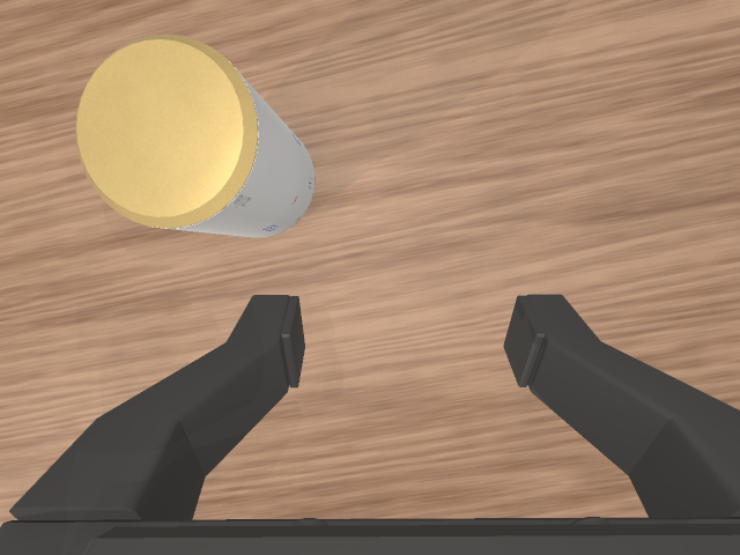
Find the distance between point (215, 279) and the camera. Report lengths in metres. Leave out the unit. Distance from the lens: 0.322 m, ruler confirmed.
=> 0.322
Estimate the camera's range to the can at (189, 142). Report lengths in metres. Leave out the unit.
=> 0.181
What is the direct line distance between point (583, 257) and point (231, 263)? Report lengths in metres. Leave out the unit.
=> 0.273
